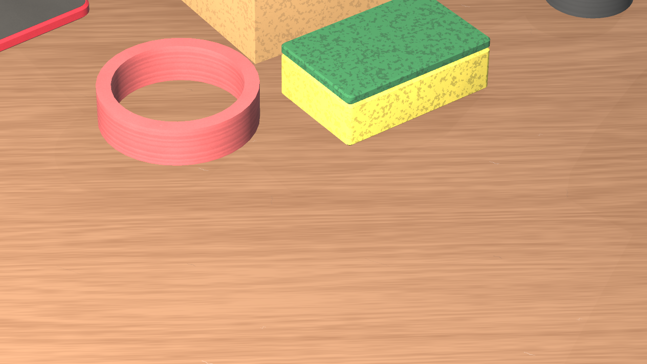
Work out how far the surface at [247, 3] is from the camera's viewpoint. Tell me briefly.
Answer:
About 4.5 ft.
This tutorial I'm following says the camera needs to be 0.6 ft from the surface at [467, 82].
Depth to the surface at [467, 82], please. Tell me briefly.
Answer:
About 4.5 ft from the camera.
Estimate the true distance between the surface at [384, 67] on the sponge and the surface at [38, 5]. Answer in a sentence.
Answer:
They're about 0.8 ft apart.
